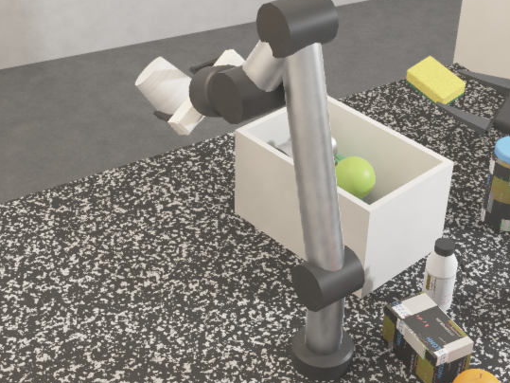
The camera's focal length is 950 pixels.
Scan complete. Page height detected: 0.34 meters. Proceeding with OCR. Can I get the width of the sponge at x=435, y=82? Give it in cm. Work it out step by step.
Distance from the camera ≈ 173.9 cm
Opposite edges: (424, 96), (446, 68)
Apparent size = sqrt((446 - 424)^2 + (96 - 68)^2) = 36 px
Physical size = distance from the camera * apparent size / focal length = 173.9 * 36 / 950 = 6.6 cm
